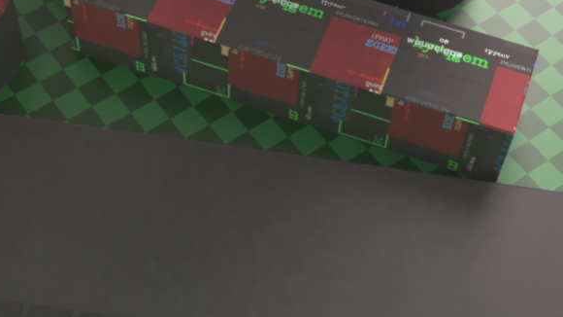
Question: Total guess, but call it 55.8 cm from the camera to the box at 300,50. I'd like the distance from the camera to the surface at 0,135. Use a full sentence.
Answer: Relative to the camera, the surface at 0,135 sits at a depth of 48.4 cm.

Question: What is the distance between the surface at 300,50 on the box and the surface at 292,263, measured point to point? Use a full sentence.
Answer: The surface at 300,50 on the box and the surface at 292,263 are 8.8 cm apart.

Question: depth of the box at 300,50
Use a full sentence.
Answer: Along the camera's viewing axis, the box at 300,50 is 48.1 cm out.

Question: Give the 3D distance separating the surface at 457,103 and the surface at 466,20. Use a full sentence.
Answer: Between the surface at 457,103 and the surface at 466,20, the distance is 8.6 cm.

